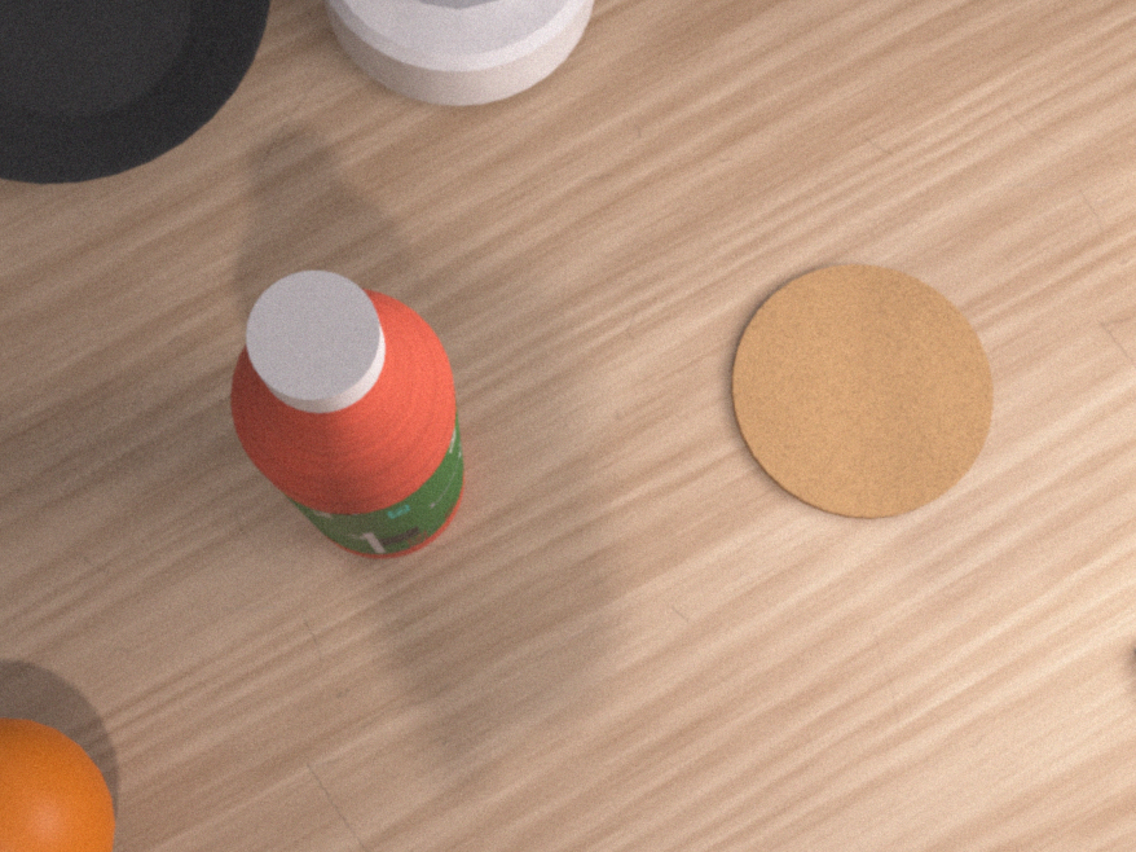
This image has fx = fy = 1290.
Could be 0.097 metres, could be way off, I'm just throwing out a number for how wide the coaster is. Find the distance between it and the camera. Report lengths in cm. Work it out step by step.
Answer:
True size ≈ 9.5 cm
Edges: (731, 391), (993, 391)
Size in pixels = 993 − 731 = 262 px
Depth = focal length × true size ÷ size in pixels = 1290 × 9.5 ÷ 262 = 46.8 cm
